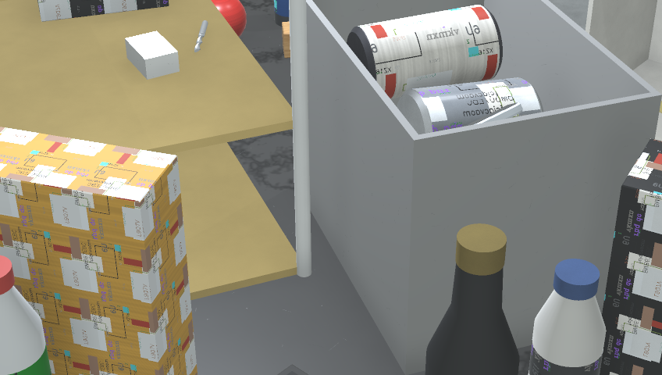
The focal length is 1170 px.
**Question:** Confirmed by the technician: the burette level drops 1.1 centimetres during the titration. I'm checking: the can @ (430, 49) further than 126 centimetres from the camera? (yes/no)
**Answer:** No.

